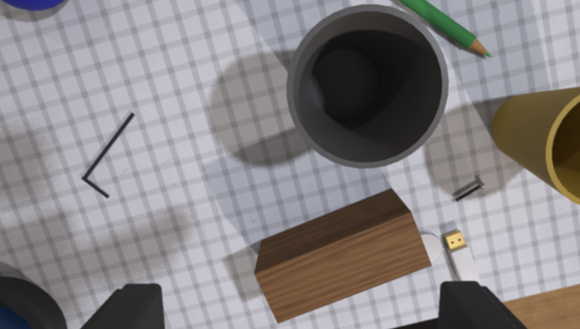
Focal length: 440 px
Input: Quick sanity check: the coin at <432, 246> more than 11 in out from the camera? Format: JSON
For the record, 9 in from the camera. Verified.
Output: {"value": false}
